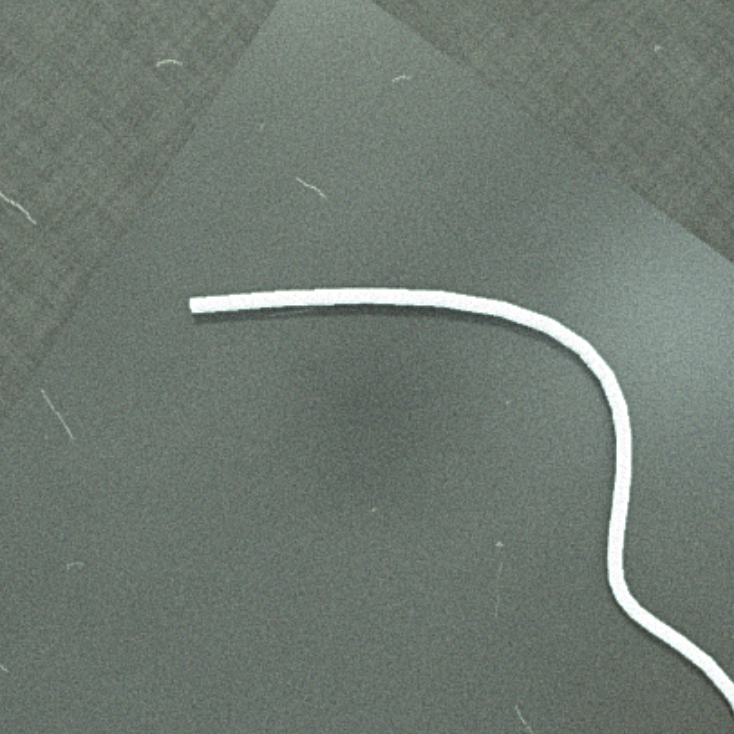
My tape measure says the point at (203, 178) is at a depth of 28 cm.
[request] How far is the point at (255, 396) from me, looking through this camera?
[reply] 28.3 cm.
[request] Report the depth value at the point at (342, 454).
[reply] It's 28.4 cm away.
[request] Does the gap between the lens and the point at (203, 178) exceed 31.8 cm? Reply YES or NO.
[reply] NO
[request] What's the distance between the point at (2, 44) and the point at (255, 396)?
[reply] Straight line: 14.3 cm.
